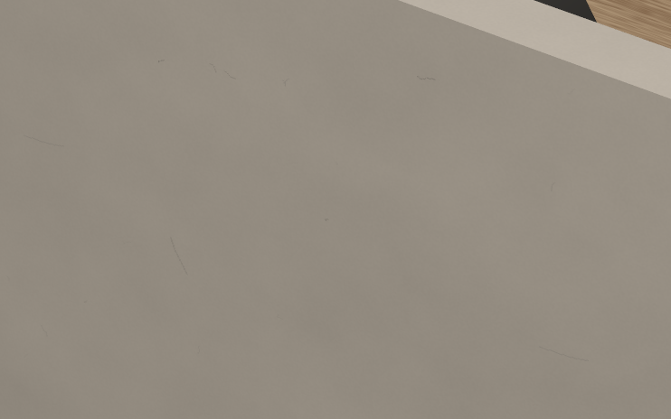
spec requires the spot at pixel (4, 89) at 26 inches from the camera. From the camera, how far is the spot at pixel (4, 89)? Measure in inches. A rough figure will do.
29
